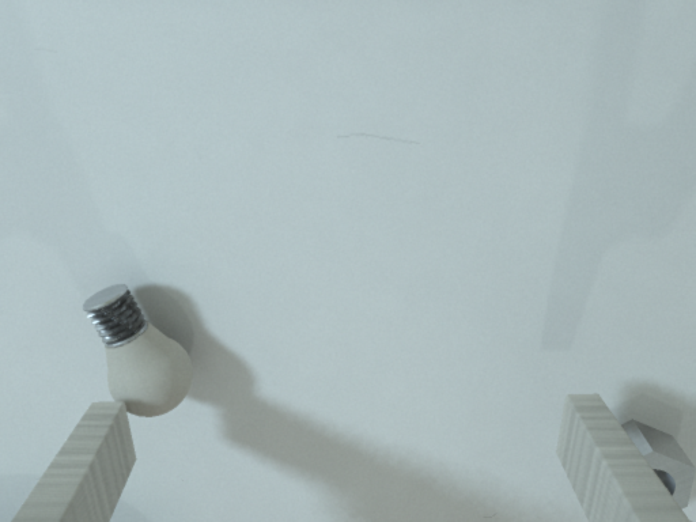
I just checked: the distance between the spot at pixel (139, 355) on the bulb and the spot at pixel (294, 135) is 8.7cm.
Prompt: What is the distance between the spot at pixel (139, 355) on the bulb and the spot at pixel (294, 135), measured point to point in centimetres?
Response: 8.7

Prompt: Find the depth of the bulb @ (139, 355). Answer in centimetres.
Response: 19.3

